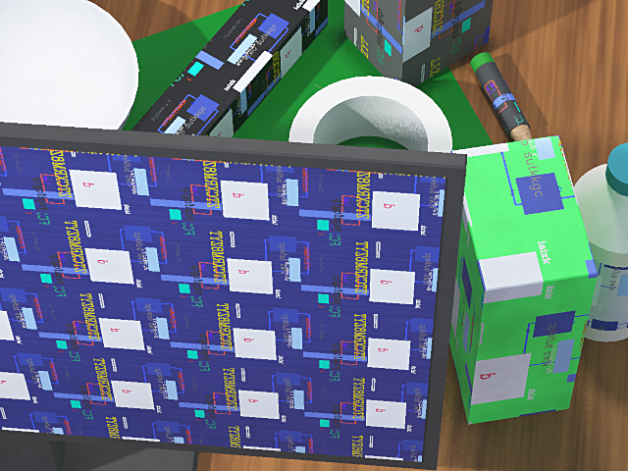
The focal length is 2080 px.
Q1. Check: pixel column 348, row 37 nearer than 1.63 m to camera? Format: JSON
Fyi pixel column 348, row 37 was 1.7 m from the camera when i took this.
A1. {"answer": false}

